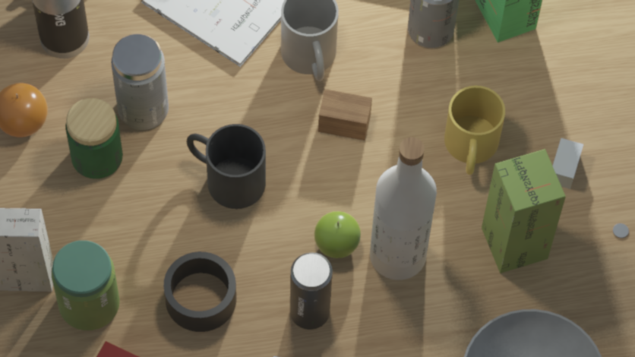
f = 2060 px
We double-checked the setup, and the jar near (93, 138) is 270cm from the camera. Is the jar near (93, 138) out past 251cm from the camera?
yes
